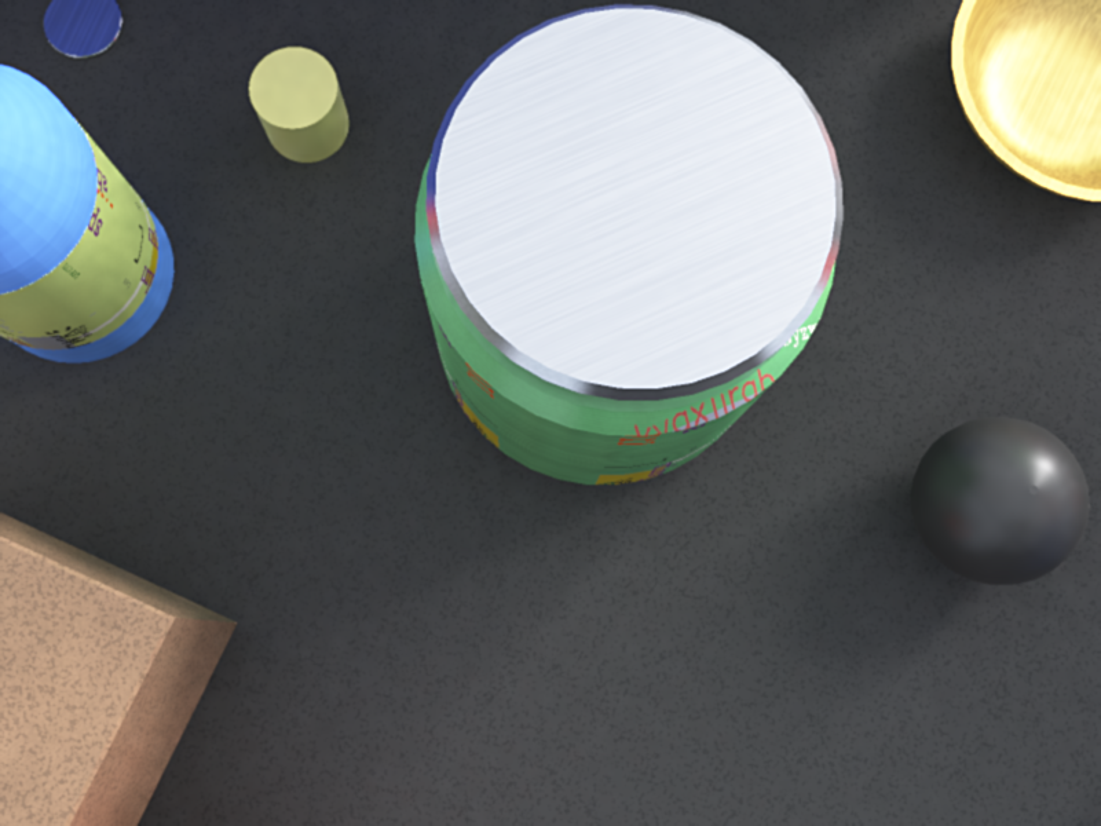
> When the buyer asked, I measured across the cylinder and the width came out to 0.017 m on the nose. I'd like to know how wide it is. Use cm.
1.7 centimetres
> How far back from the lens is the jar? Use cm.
~17.7 centimetres
